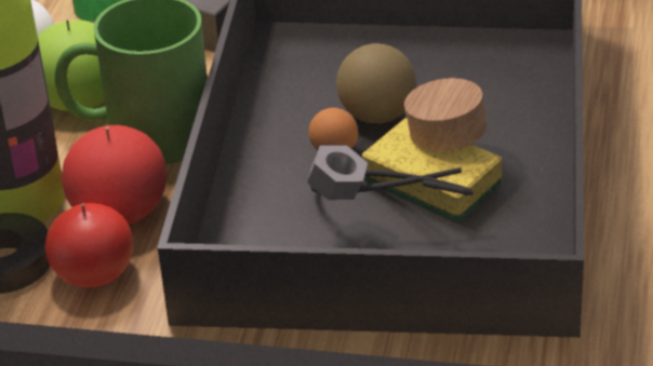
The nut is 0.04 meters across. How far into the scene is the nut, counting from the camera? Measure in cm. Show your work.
Physical size = 4.0 cm (as stated)
Edge pixels: (314, 163), (361, 183)
Size in pixels = √((361 − 314)² + (183 − 163)²) = 51 px
Focal length ≈ 1740 px
Distance from the camera = focal length × physical size ÷ size in pixels = 1740 × 4.0 ÷ 51 = 136.5 cm
